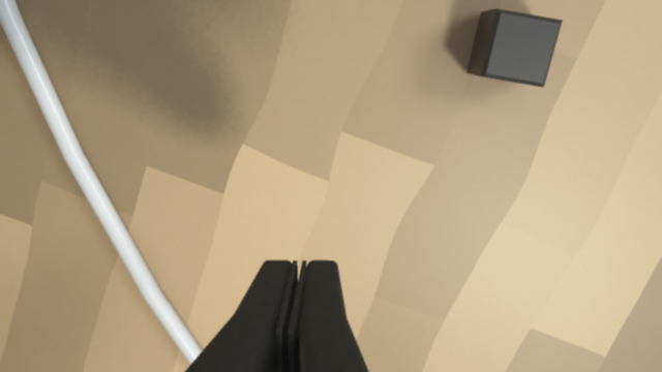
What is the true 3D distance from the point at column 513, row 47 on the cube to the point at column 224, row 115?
approximately 9.6 centimetres
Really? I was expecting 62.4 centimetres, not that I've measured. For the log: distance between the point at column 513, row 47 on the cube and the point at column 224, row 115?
approximately 9.6 centimetres
